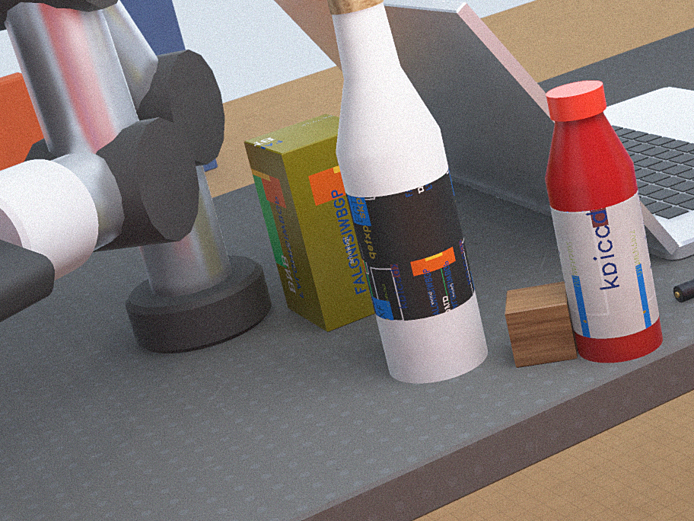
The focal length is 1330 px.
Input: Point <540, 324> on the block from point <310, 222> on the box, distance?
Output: 18.3 cm
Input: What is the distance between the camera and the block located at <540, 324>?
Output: 74.5 cm
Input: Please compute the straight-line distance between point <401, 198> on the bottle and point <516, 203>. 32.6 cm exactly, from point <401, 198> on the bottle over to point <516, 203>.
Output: 32.6 cm
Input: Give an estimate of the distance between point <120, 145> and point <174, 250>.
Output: 12.6 cm
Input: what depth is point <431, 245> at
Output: 74.1 cm
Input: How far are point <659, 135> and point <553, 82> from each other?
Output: 34.1 cm
